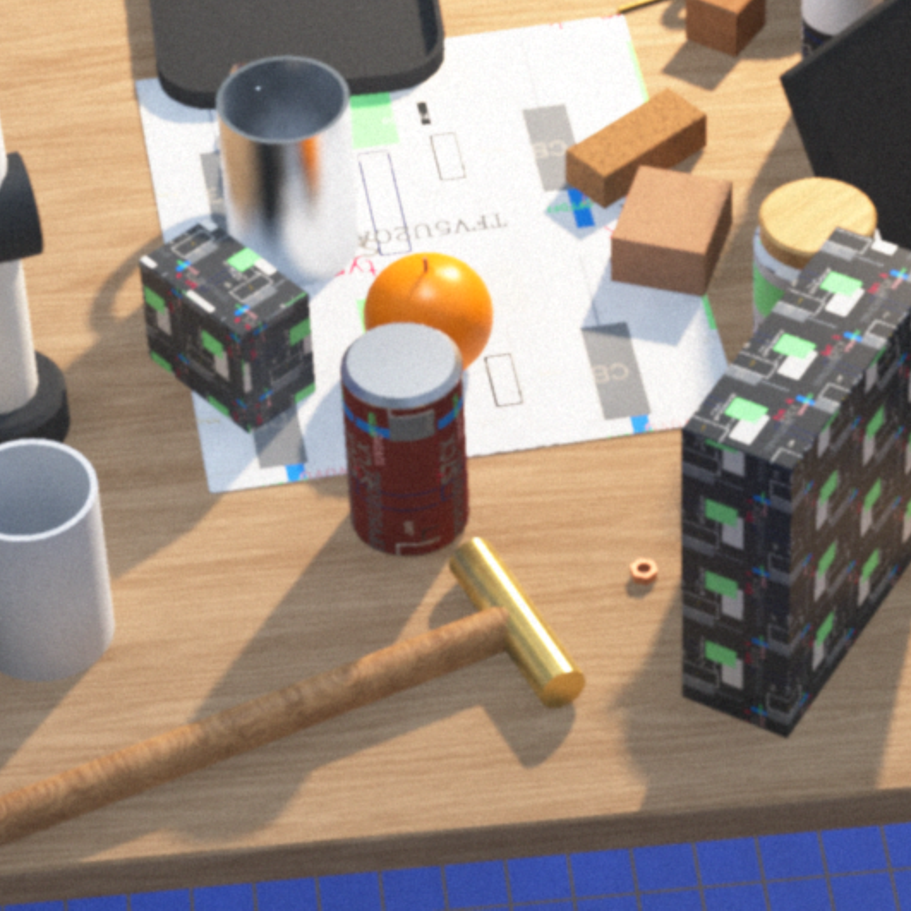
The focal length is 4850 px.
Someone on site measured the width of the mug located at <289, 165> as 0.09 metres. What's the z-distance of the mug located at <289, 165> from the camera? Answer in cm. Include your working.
Actual span = 9.0 cm (from the question)
Endpoints: (224, 175), (352, 167)
Span in pixels = √((352 - 224)² + (175 - 167)²) = 128 px
Distance = focal length × actual span / span in pixels = 4850 × 9.0 / 128 = 341.0 cm
